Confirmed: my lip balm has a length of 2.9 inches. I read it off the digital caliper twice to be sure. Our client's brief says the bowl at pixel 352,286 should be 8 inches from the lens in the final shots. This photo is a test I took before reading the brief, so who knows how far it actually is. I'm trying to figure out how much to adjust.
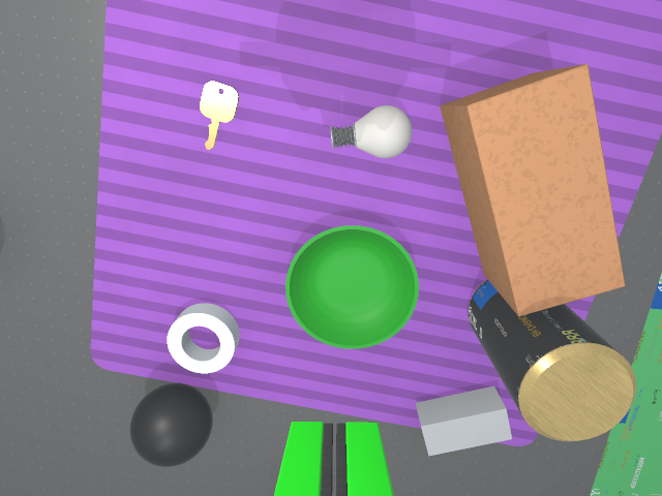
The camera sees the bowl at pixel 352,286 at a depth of 14.5 inches.
